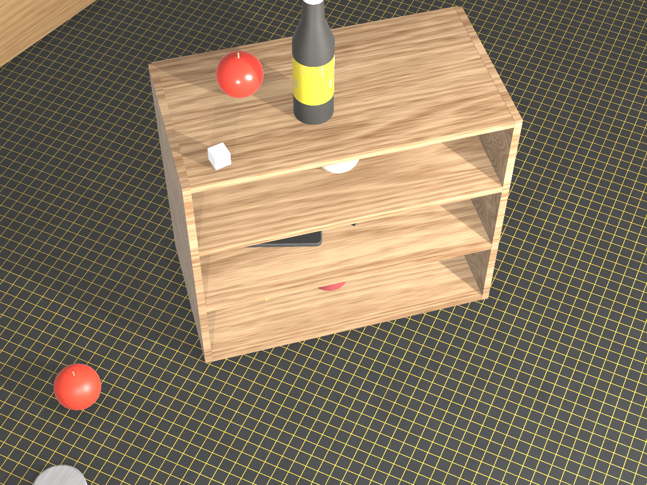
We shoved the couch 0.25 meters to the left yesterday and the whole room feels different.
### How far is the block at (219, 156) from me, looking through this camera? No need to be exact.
Somewhere near 1.7 meters.

